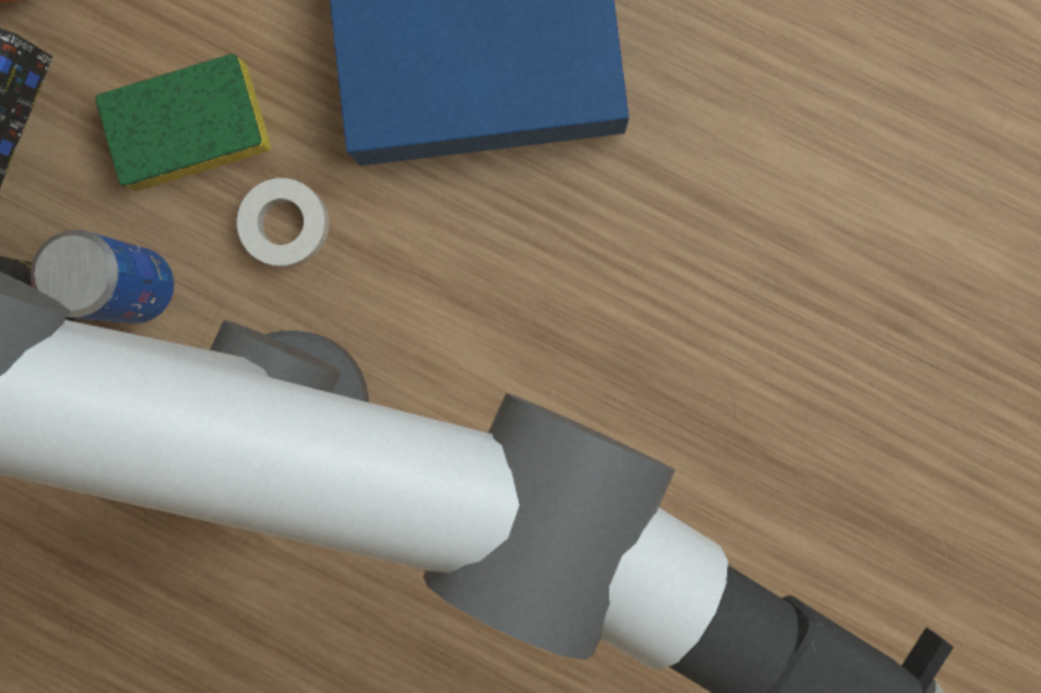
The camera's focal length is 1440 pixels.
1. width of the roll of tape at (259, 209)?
0.062 m
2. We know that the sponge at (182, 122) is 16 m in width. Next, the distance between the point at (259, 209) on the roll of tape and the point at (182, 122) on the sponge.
0.077 m
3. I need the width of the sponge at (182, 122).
I think there's been a mix-up: it looks like 0.069 m, not 16 m.
